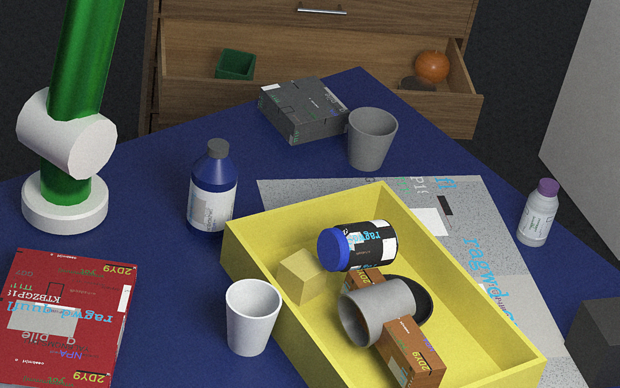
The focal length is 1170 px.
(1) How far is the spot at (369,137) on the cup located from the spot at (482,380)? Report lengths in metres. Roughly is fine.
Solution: Roughly 0.5 m.
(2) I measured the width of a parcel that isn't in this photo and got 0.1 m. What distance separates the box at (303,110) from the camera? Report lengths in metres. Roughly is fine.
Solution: Roughly 1.9 m.
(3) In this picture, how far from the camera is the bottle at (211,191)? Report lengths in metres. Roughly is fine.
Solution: Roughly 1.6 m.
